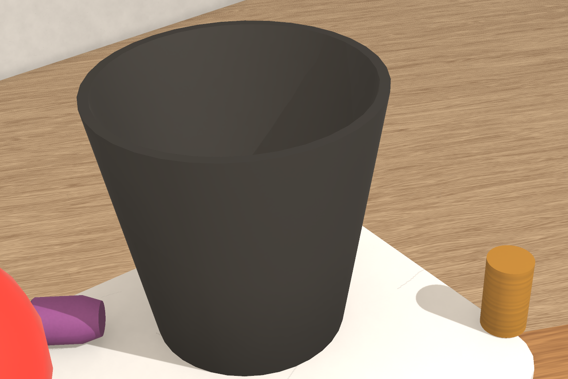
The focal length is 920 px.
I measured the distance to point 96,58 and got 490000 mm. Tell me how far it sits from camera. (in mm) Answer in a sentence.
It looks closer to 3352 mm, so I'd double-check that 490000 mm.
